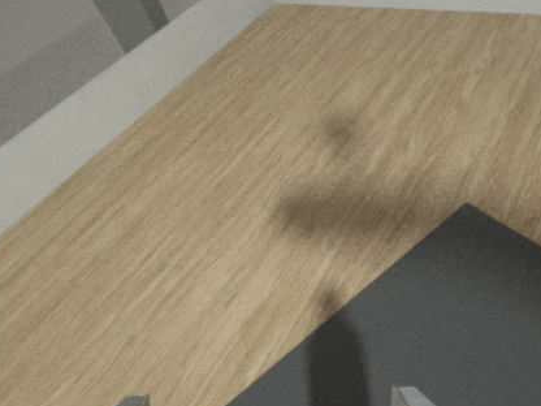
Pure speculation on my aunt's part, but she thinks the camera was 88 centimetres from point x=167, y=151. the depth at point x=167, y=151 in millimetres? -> 765 millimetres
